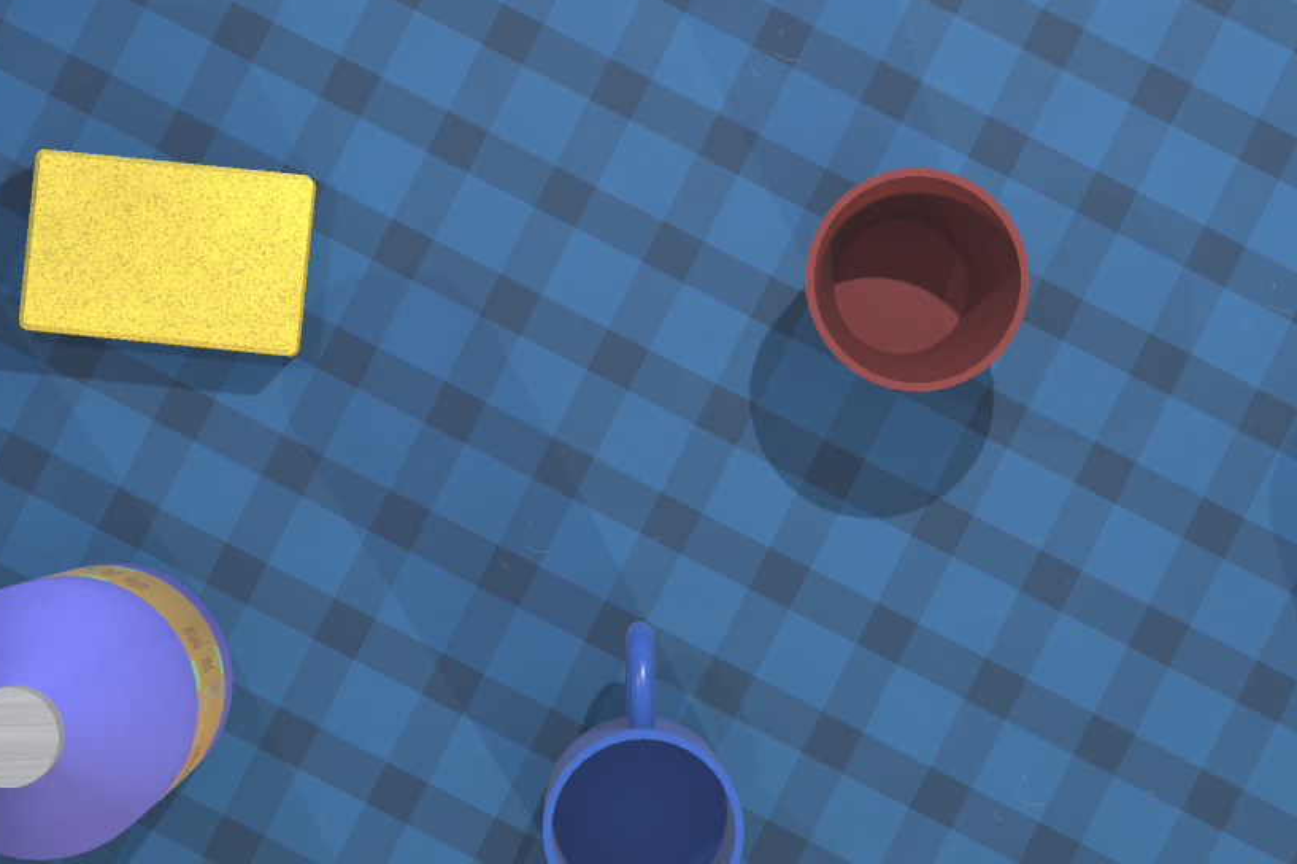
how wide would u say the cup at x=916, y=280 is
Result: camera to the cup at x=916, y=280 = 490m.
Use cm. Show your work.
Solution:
490m can't be right, so I'll go by the picture.
Distance ≈ 156.0 cm
Endpoints: (805, 280), (1027, 280)
Size in pixels = 1027 - 805 = 222 px
Focal length ≈ 4370 px
True size = distance · size in pixels / focal length = 156.0 · 222 / 4370 = 7.9 cm
